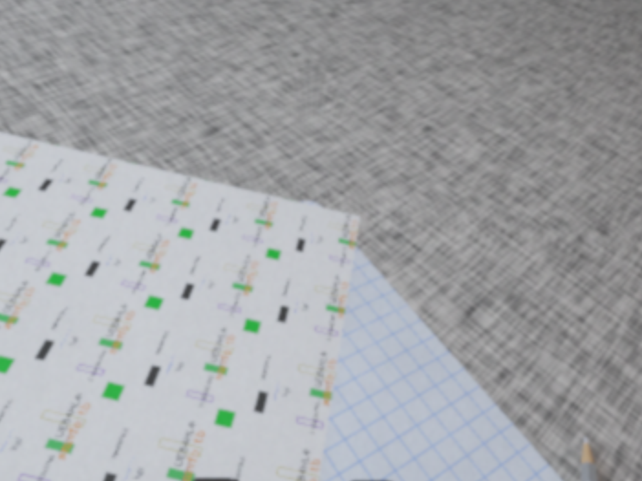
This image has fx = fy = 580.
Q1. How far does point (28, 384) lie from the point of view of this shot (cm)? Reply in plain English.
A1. The range from the camera to point (28, 384) is 25.3cm.

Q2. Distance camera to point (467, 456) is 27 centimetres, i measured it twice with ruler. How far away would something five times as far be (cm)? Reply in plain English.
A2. It works out to 135cm.

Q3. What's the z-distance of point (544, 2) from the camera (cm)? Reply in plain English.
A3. The distance between the lens and point (544, 2) is 67.2cm.

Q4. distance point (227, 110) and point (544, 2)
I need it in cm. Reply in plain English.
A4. The segment joining point (227, 110) and point (544, 2) has a length of 44.5cm.

